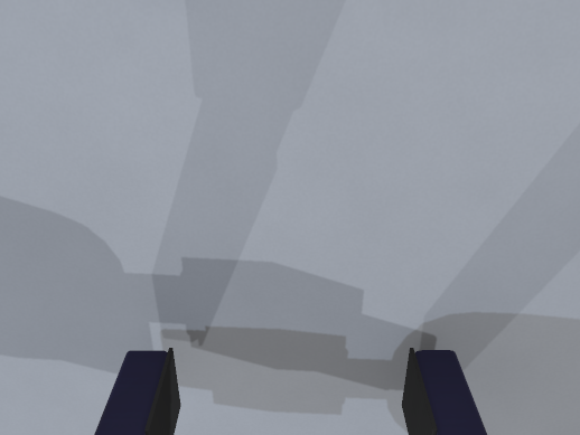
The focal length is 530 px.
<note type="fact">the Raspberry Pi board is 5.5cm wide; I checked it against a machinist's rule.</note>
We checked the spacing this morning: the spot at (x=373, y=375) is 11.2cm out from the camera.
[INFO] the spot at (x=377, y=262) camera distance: 9.8cm.
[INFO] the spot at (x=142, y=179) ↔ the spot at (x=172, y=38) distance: 2.5cm.
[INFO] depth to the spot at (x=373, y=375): 11.2cm.
